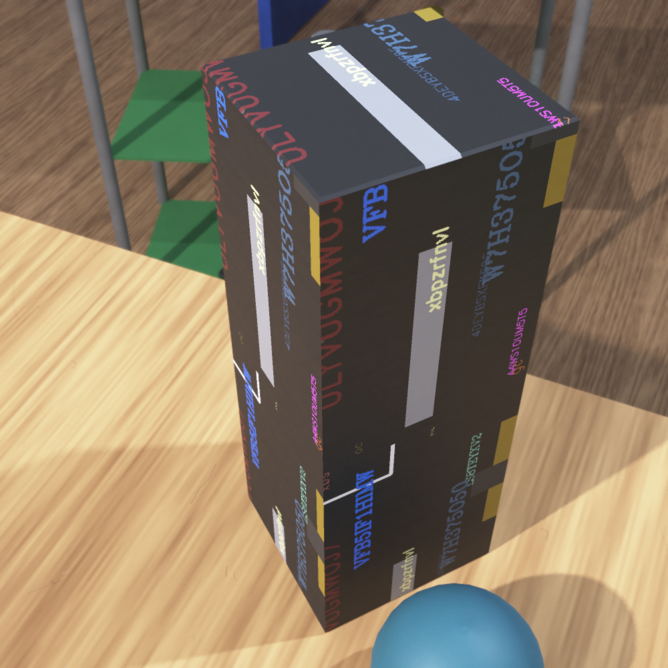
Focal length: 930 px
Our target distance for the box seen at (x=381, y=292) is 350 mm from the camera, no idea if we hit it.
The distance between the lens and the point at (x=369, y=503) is 301 mm.
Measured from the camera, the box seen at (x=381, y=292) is 237 mm away.
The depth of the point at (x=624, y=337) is 1560 mm.
